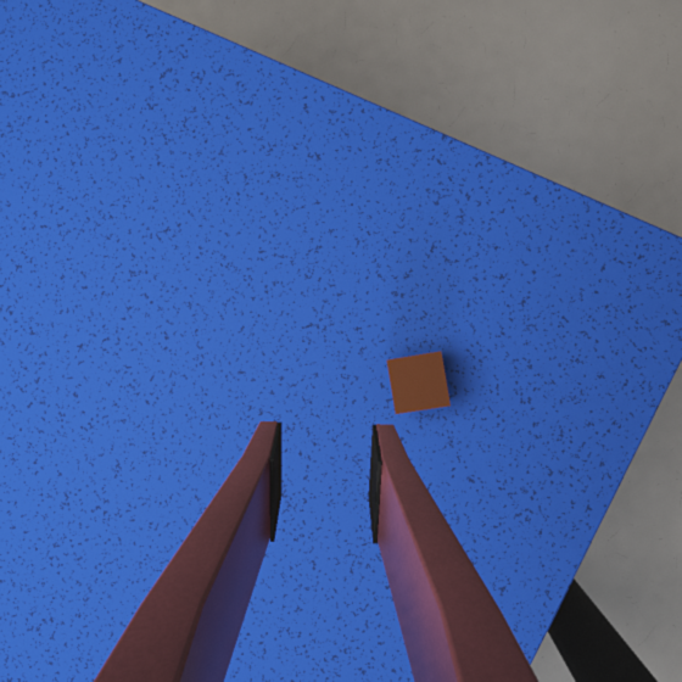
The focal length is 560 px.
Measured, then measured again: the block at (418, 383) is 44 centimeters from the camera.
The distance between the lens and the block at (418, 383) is 44 centimeters.
